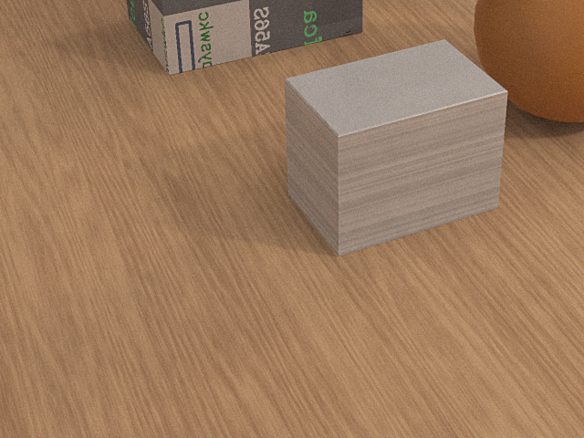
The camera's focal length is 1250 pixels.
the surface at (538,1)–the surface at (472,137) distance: 6.9 centimetres
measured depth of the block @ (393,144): 43.5 centimetres
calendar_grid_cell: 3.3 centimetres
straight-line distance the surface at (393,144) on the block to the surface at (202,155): 10.5 centimetres
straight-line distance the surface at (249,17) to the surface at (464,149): 15.5 centimetres
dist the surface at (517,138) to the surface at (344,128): 11.7 centimetres
